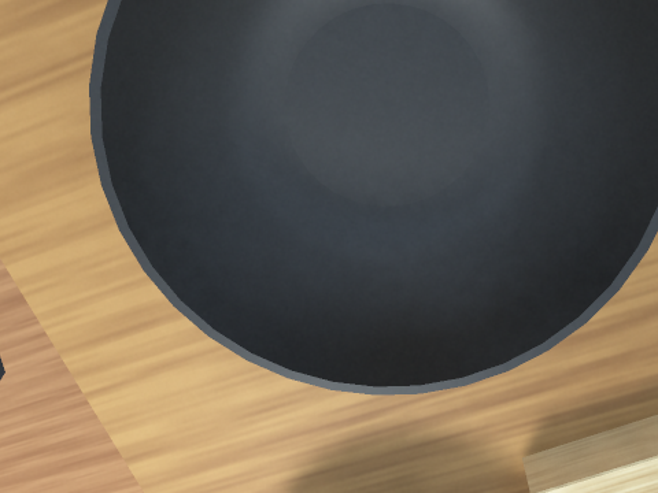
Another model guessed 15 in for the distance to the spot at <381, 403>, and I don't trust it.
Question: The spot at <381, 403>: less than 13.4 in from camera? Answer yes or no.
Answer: yes

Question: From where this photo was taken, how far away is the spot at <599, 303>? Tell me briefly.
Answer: Estimated at 8 in.

